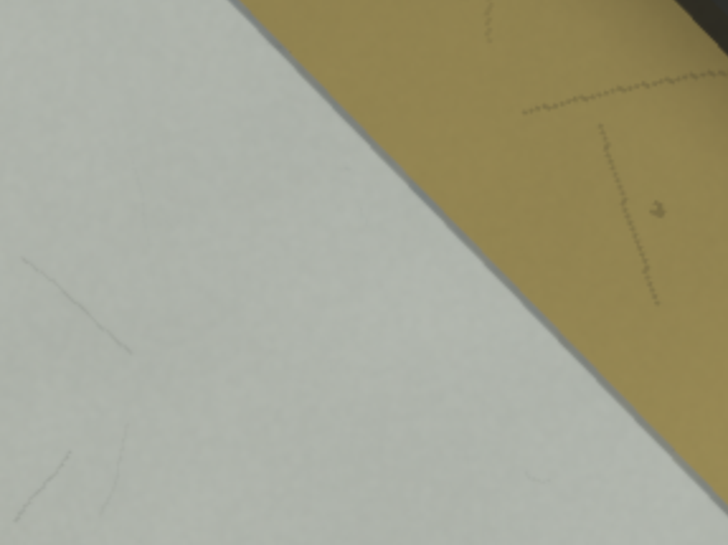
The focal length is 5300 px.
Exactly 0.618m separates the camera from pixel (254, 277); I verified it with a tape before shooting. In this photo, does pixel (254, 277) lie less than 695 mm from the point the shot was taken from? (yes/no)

Yes.

